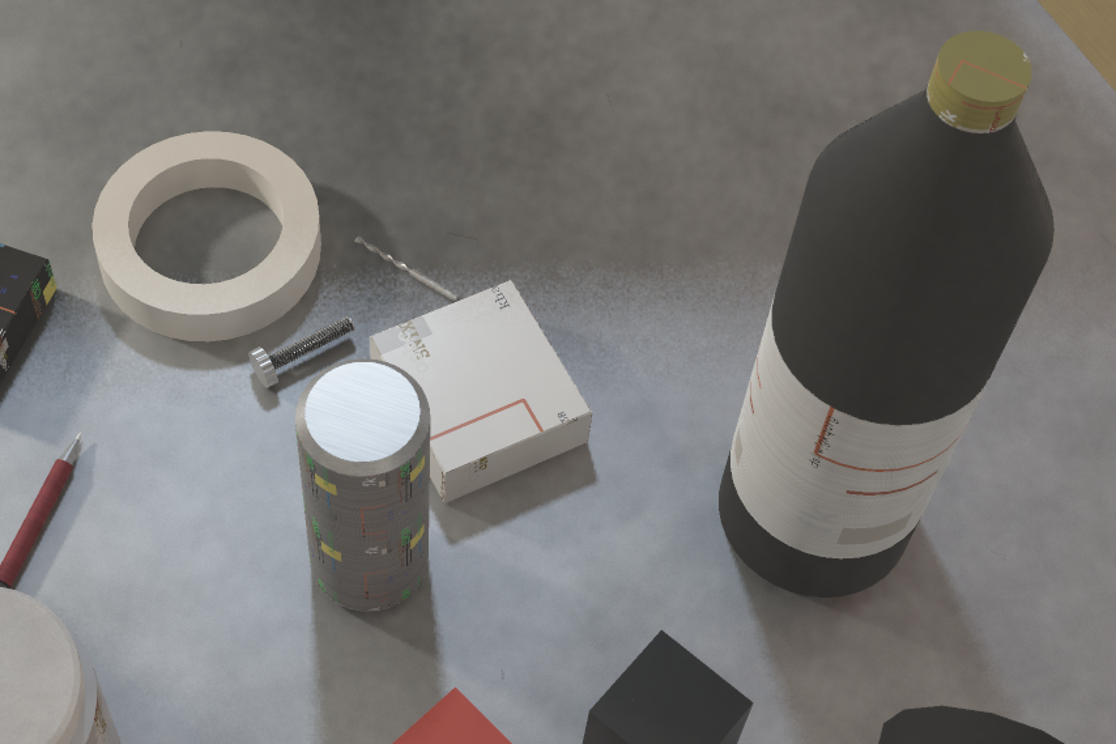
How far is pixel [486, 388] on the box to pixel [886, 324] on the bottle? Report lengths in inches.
9.7 inches
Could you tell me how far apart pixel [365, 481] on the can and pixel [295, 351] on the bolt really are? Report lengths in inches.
7 inches
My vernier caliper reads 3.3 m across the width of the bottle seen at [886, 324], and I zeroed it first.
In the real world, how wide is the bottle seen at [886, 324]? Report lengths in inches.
About 3.3 inches, going by the photo. Is 3.3 m a typo?
